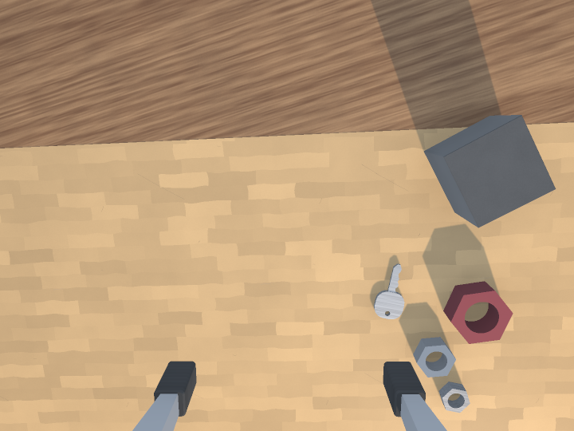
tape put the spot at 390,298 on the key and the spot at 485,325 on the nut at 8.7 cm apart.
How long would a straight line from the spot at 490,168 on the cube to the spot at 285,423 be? Roughly 31 cm.
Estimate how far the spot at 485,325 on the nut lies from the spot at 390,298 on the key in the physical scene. 8.7 cm.
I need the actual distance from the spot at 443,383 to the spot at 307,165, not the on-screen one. Roughly 24.7 cm.
